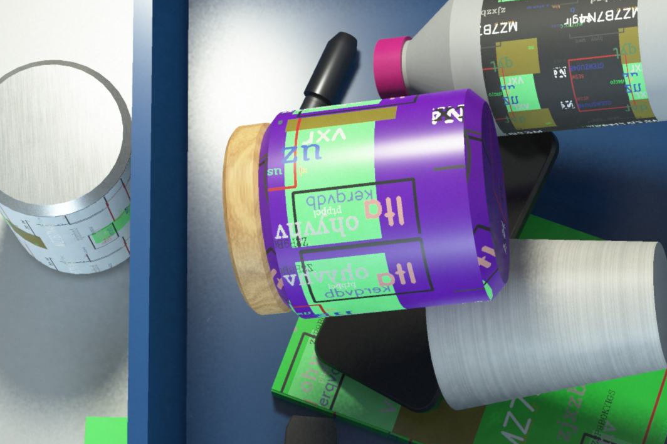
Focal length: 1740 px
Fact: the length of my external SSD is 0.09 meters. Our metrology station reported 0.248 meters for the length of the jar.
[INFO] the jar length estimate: 0.248 meters
